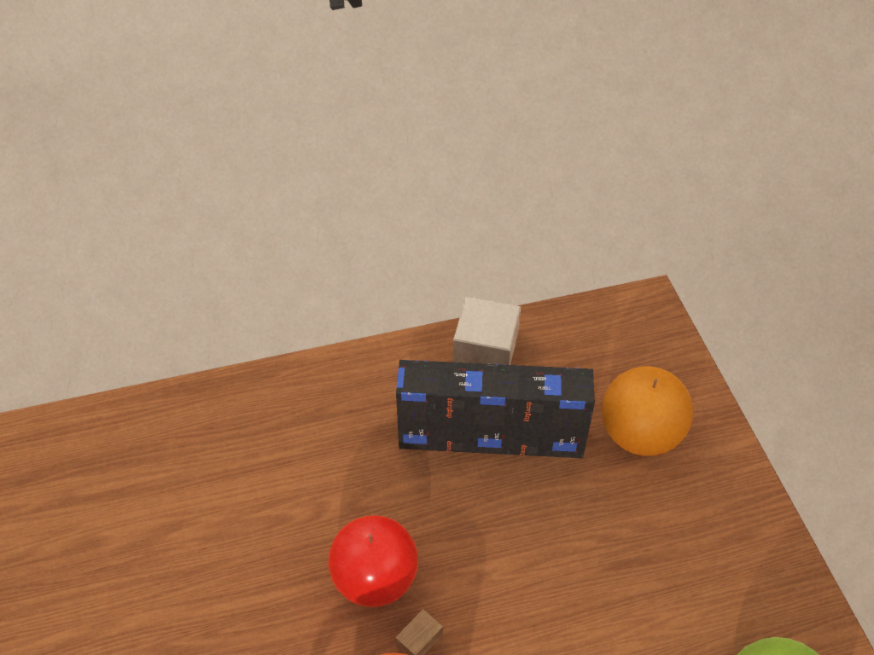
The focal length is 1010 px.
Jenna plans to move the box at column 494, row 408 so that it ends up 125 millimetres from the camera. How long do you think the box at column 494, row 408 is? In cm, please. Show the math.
Distance ≈ 87.1 cm
Opposite edges: (397, 404), (591, 413)
Size in pixels = √((591 − 397)² + (413 − 404)²) = 194 px
True size = distance × size in pixels ÷ focal length = 87.1 × 194 ÷ 1010 = 16.7 cm
